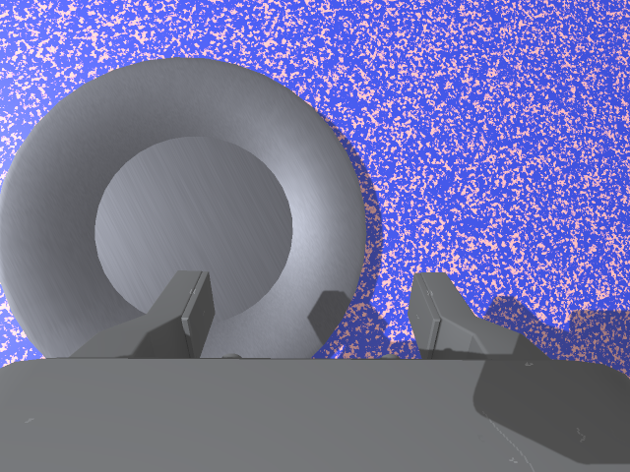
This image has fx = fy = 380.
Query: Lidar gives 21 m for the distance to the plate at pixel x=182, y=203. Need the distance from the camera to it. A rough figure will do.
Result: It looks closer to 21 centimetres, so I'd double-check that 21 m.
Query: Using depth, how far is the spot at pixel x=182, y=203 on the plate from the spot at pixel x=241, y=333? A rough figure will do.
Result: It comes to 8 centimetres.
